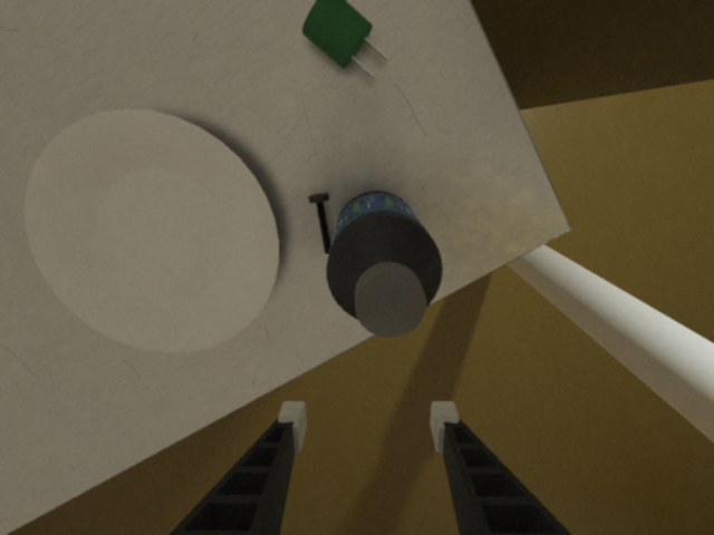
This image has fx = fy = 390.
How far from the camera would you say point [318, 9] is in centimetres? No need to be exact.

22 centimetres

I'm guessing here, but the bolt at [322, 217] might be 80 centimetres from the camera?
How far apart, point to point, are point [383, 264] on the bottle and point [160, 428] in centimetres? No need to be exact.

30 centimetres

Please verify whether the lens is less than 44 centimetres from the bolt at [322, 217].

yes

